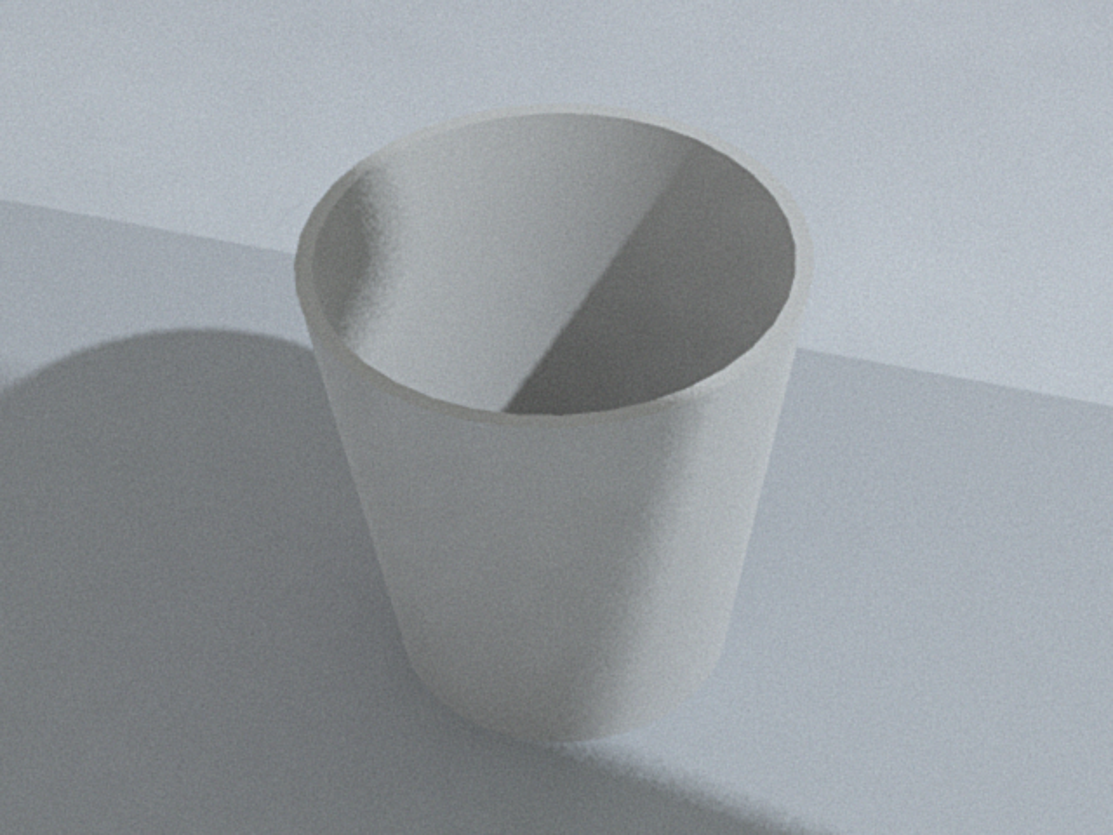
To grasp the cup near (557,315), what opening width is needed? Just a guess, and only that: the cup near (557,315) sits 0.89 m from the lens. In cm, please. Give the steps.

Depth ≈ 46.3 cm
Opposite edges: (356, 481), (795, 346)
Size in pixels = √((795 − 356)² + (481 − 346)²) = 459 px
Focal length ≈ 2780 px
Real size = depth × size in pixels / focal length = 46.3 × 459 / 2780 = 7.6 cm
